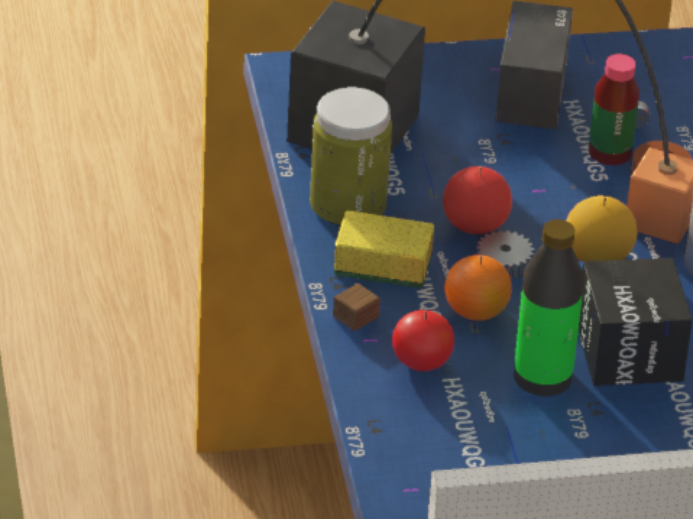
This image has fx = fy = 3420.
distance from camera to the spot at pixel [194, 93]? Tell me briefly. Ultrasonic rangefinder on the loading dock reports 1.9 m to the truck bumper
Maybe 4.95 m.
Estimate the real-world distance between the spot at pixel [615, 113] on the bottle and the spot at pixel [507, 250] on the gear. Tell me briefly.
Estimated: 0.21 m.
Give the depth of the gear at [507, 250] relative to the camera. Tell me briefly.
The camera is 3.45 m from the gear at [507, 250].
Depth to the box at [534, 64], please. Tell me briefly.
It's about 3.59 m away.
